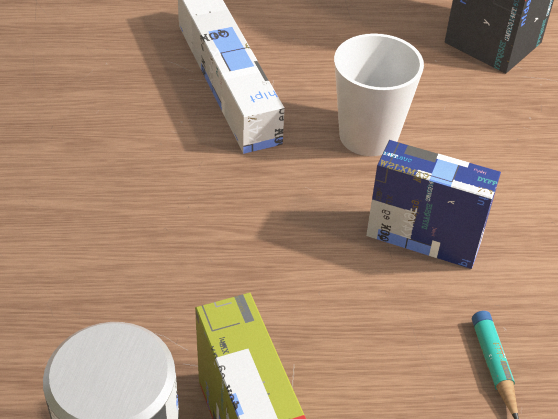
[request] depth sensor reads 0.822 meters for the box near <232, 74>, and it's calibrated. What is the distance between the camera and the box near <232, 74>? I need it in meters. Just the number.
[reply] 0.822
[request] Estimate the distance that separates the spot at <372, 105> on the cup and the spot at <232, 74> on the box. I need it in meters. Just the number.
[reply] 0.131
